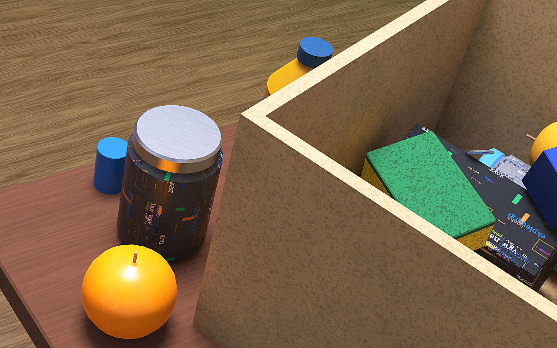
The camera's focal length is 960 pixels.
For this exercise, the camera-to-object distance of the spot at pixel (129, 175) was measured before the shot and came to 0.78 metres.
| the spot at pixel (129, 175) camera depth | 0.78 metres |
